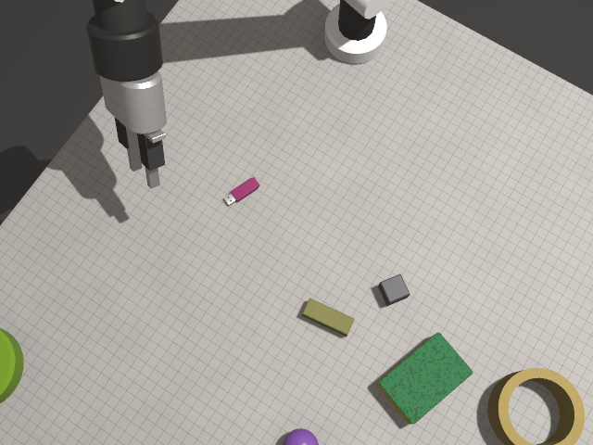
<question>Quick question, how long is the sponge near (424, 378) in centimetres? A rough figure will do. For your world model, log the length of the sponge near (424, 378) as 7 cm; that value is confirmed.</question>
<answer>I'll go with the given 7 cm.</answer>
